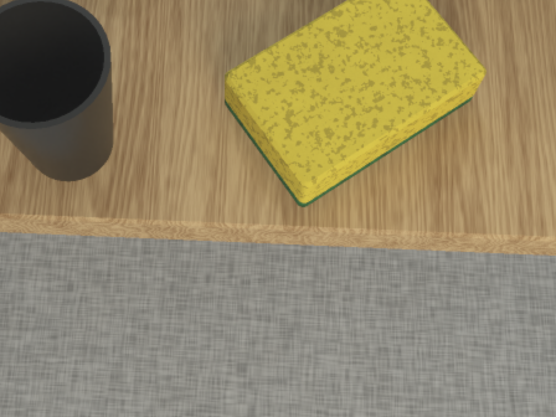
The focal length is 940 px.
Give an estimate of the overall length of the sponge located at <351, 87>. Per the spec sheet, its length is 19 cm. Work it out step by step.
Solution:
True size ~ 19.0 cm (given)
There's nothing to calculate: the length is 19.0 cm.
